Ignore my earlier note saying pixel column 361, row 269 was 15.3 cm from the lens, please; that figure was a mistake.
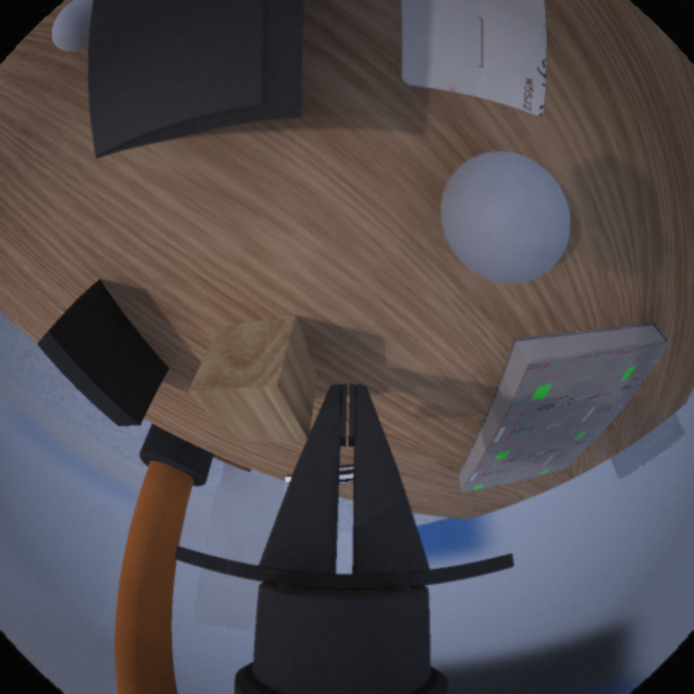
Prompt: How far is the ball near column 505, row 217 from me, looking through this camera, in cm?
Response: 5.6 cm

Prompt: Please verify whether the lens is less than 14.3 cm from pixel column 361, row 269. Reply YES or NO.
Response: YES

